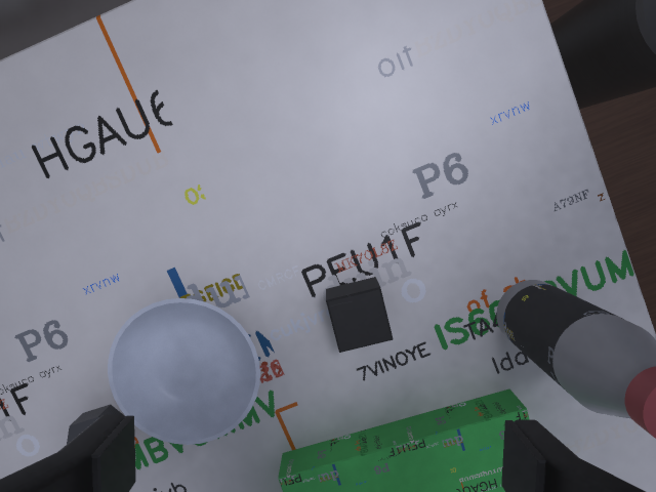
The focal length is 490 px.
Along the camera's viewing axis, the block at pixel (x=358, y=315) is 32 centimetres out.
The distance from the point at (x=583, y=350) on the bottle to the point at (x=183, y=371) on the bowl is 27 centimetres.
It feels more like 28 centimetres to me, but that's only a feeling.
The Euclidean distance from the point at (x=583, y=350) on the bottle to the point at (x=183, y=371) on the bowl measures 27 centimetres.
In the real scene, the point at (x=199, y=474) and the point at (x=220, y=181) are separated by 22 centimetres, point to point.
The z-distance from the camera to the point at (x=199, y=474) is 38 centimetres.
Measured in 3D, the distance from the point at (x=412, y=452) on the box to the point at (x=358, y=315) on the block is 11 centimetres.
